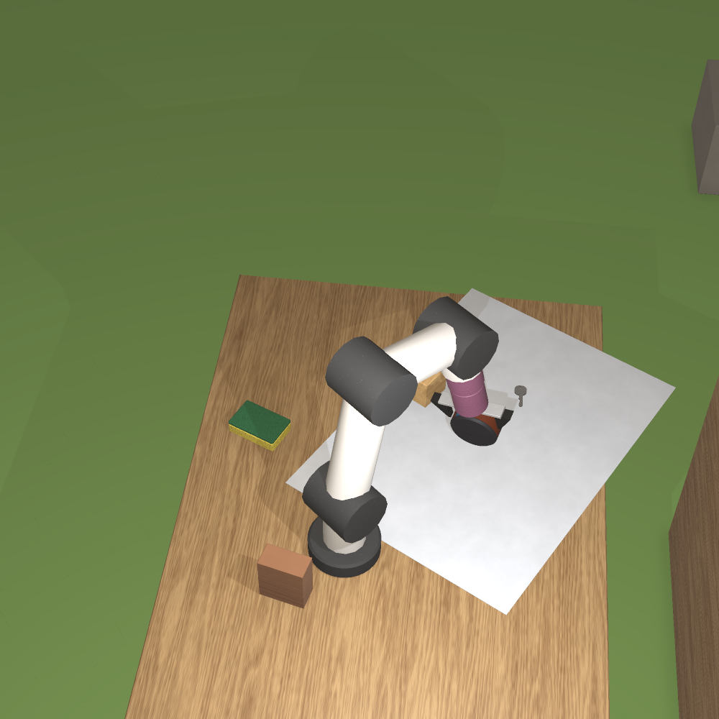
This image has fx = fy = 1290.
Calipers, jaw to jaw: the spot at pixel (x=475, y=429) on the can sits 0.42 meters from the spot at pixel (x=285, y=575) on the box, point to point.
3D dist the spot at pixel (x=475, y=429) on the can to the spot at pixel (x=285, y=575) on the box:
0.42 meters
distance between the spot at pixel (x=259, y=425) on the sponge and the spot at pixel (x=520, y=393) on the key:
0.48 meters
